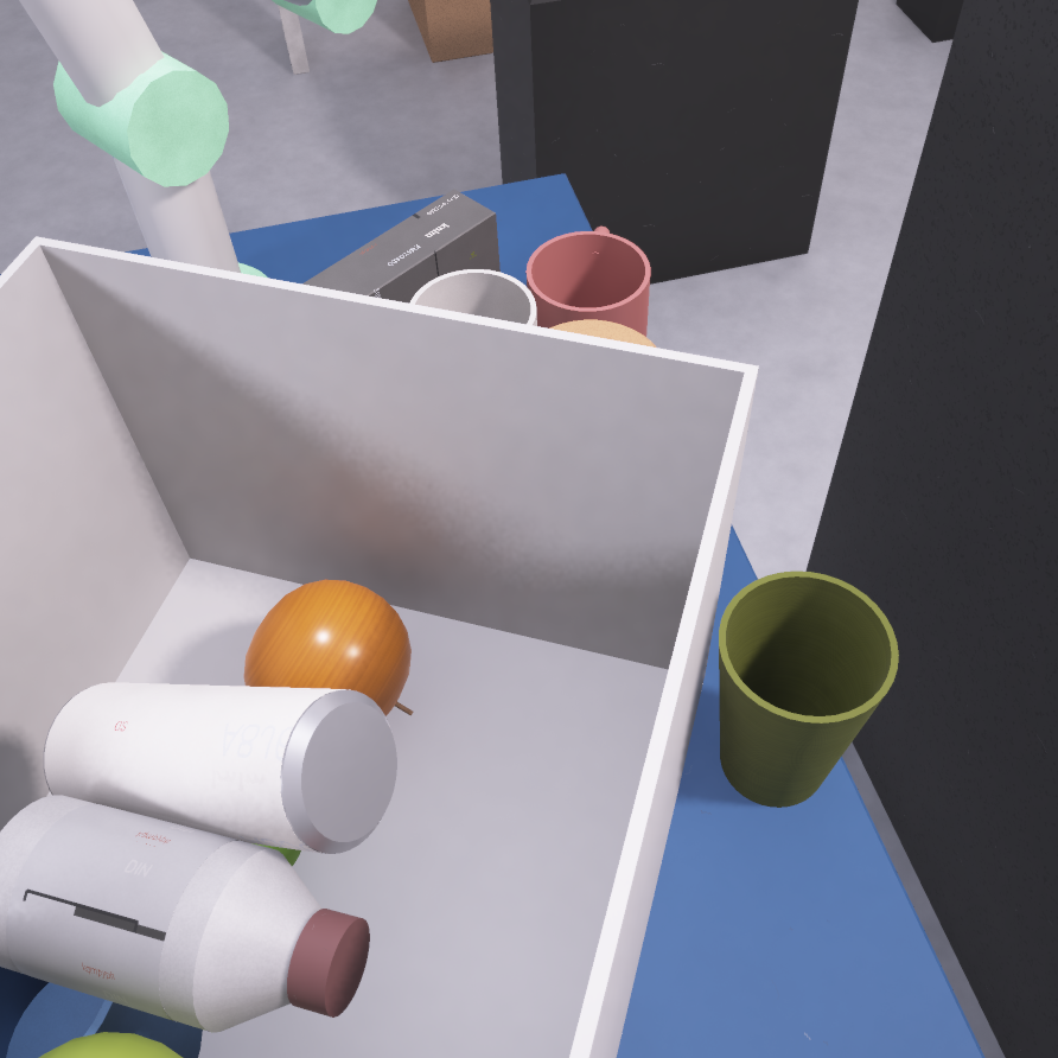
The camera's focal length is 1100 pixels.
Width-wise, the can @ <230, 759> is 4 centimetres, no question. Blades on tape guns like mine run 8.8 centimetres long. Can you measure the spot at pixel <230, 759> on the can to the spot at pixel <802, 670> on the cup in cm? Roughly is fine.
23 centimetres.
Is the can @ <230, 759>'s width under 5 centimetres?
Yes.
